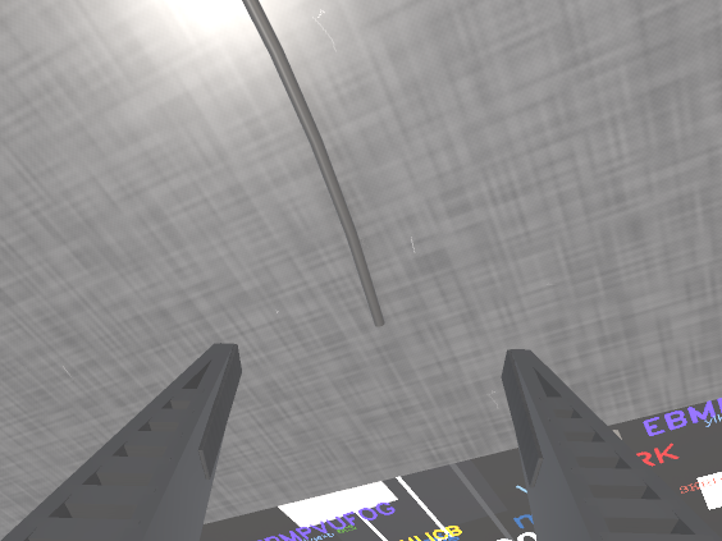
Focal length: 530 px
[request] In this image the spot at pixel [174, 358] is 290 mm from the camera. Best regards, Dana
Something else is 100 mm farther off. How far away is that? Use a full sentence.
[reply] It works out to 390 mm.
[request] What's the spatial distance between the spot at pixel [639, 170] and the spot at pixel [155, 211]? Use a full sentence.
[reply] Taking depth into account, the spot at pixel [639, 170] and the spot at pixel [155, 211] are 209 mm apart.
